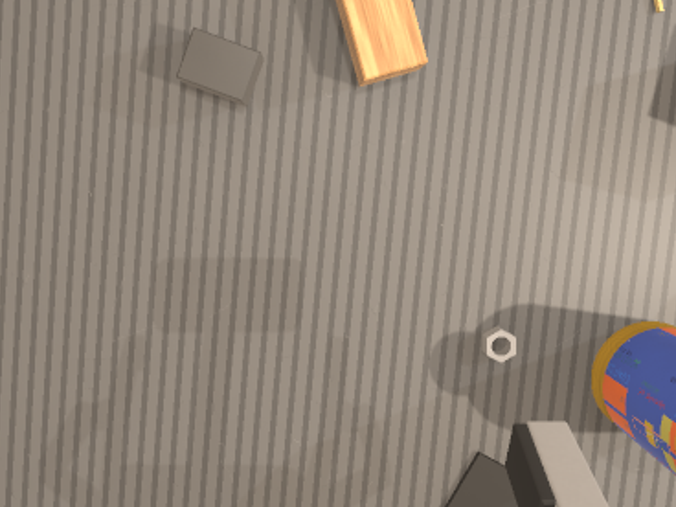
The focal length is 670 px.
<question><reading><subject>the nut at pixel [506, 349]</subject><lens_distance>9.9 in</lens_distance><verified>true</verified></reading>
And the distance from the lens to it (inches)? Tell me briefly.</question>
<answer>The depth is 9.9 in.</answer>
